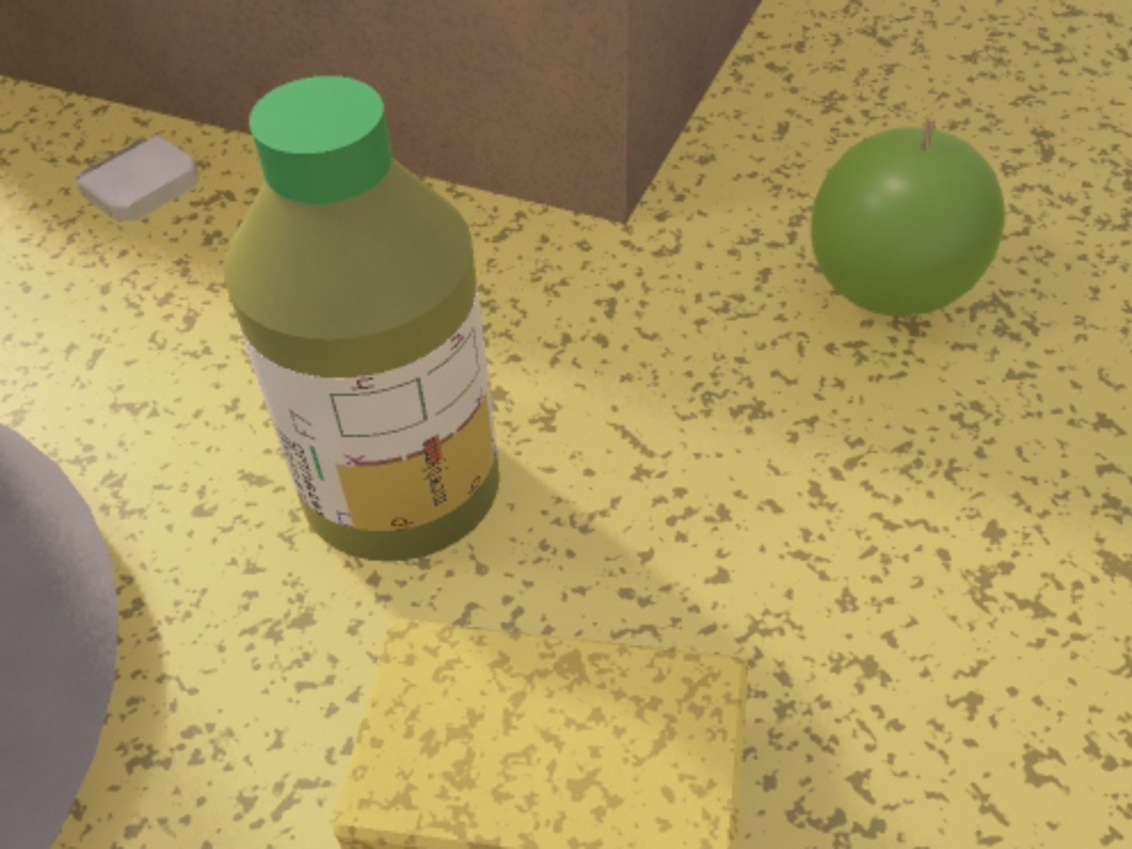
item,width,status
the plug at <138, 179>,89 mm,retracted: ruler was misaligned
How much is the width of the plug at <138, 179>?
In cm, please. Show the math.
Depth ≈ 44.5 cm
Opposite edges: (95, 203), (185, 154)
Span in pixels = √((185 - 95)² + (203 - 154)²) = 102 px
Focal length ≈ 1160 px
True span = depth × span in pixels / focal length = 44.5 × 102 / 1160 = 3.9 cm
